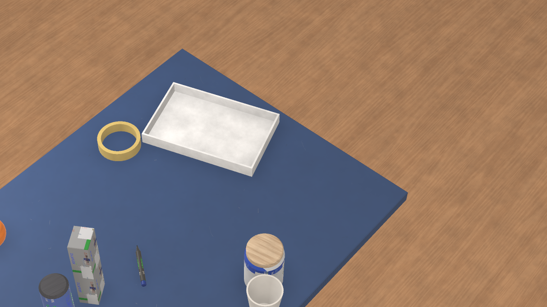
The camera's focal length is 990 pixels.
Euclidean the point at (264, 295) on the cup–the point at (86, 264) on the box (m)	0.34
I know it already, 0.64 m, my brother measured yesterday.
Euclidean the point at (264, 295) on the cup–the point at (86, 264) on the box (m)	0.64
